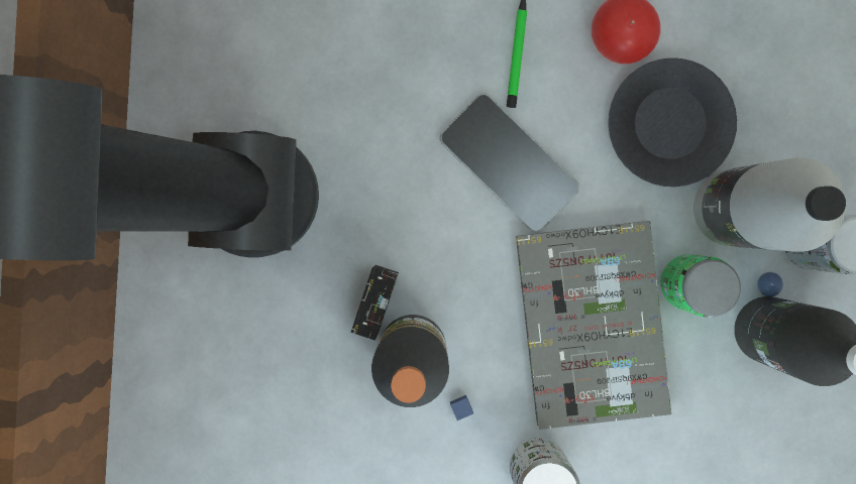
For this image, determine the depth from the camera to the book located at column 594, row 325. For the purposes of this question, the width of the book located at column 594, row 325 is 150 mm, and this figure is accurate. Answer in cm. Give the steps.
Actual size ≈ 15.0 cm (from the question)
Edge pixels: (527, 332), (661, 317)
Apparent size = √((661 − 527)² + (332 − 317)²) = 135 px
Focal length ≈ 1130 px
Distance from the camera = focal length × actual size ÷ apparent size = 1130 × 15.0 ÷ 135 = 125.6 cm
